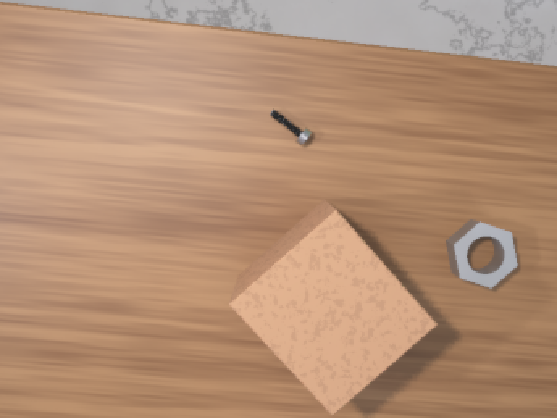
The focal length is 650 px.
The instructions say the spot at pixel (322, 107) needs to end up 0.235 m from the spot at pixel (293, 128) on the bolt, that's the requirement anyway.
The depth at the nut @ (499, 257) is 0.425 m.
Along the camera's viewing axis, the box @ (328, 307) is 0.349 m out.
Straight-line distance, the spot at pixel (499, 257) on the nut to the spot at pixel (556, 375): 0.098 m.
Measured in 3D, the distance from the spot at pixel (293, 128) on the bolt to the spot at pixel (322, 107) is 0.025 m.
